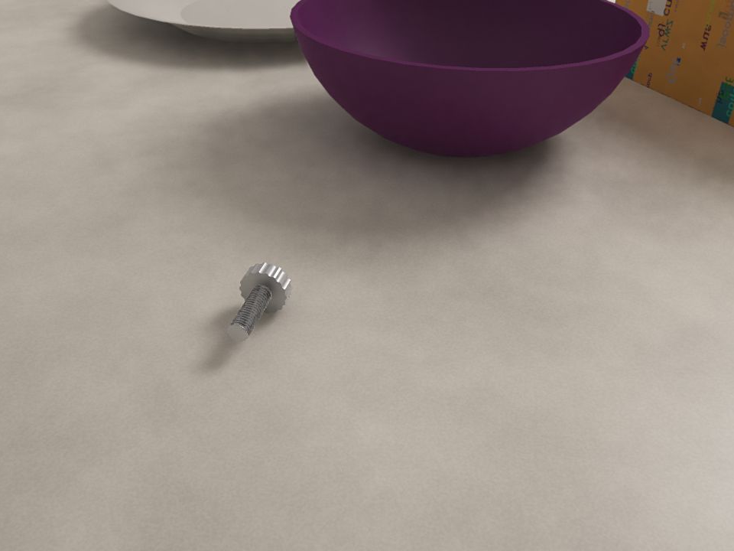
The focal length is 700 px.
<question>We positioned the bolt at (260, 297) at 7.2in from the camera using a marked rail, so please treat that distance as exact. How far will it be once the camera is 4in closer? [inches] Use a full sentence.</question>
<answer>It works out to 3.2in.</answer>
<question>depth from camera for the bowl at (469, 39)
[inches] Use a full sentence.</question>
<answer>The camera depth at the bowl at (469, 39) is 13.2in.</answer>
